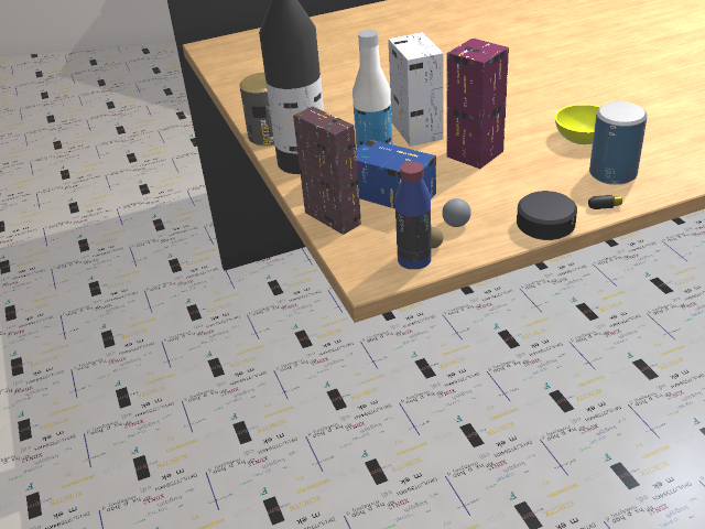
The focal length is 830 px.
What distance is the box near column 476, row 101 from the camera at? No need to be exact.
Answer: It's 129 cm away.
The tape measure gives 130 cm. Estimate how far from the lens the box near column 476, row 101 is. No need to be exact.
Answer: The camera is 130 cm from the box near column 476, row 101.
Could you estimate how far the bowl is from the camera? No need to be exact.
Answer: 145 cm from the camera.
